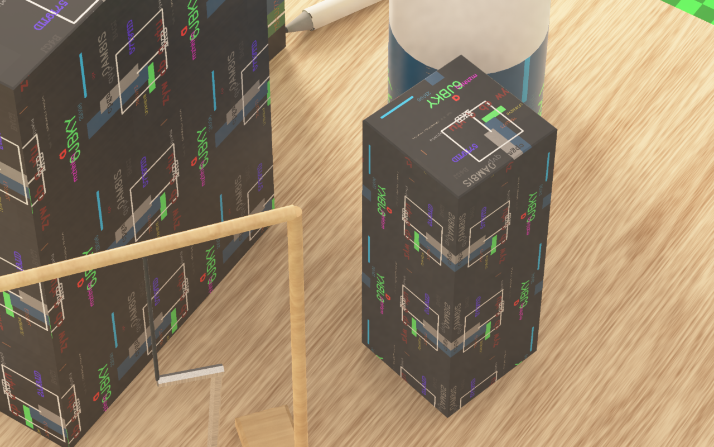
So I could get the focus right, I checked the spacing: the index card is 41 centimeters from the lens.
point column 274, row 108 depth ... 151 centimeters
